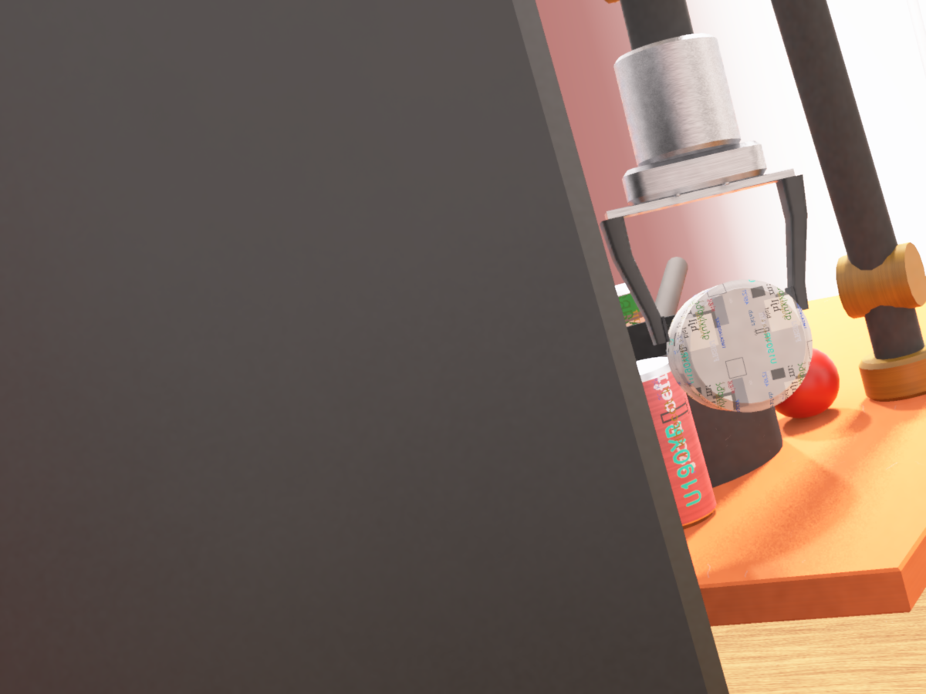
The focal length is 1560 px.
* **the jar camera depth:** 102 cm
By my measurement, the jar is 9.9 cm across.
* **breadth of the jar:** 9.9 cm
